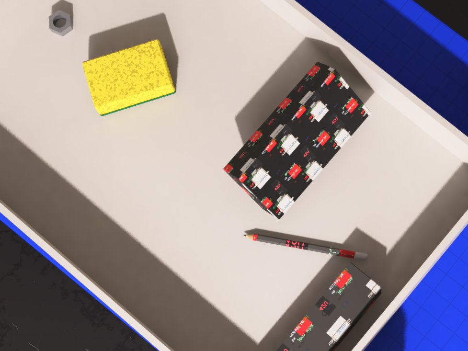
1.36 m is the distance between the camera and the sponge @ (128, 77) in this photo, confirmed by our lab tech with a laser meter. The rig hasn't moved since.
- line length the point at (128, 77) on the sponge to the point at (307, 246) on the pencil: 0.29 m
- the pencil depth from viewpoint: 1.34 m
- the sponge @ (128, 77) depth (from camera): 1.36 m
